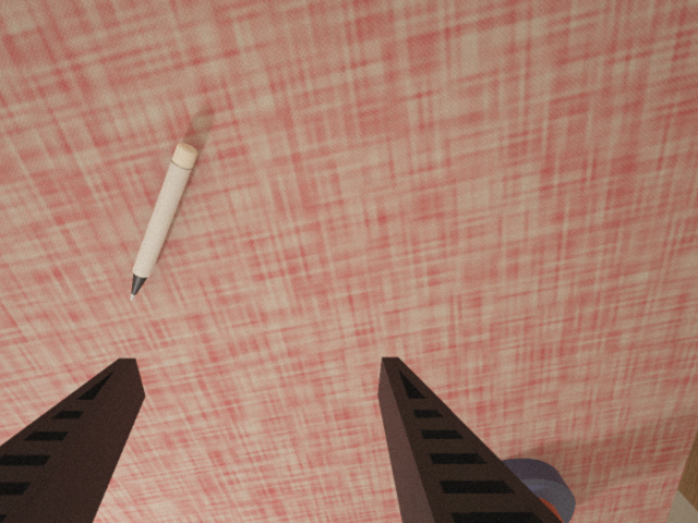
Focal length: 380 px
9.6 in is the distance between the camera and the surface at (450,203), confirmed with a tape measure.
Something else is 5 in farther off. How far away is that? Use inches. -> 14.6
